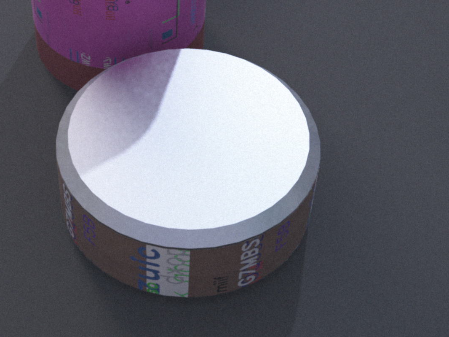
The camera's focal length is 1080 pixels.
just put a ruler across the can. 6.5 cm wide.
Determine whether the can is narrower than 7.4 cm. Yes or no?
yes

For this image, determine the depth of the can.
26.6 cm

